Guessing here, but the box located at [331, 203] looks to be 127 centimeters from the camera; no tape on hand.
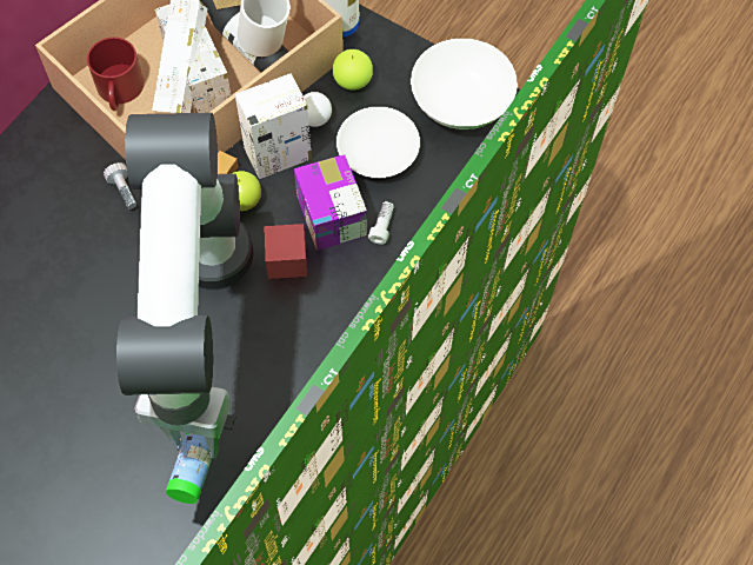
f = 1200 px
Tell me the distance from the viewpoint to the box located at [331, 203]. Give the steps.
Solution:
Actual size ≈ 9.7 cm
Opposite edges: (302, 211), (359, 192)
Size in pixels = √((359 - 302)² + (211 - 192)²) = 60 px
Distance = focal length × actual size / size in pixels = 1200 × 9.7 / 60 = 194.0 cm
